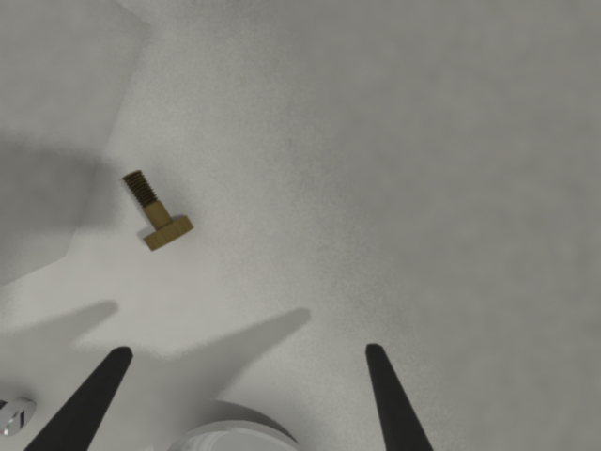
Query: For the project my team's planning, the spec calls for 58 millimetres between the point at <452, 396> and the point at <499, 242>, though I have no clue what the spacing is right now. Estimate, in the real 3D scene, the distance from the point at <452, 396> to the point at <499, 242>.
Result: Straight line: 79 millimetres.
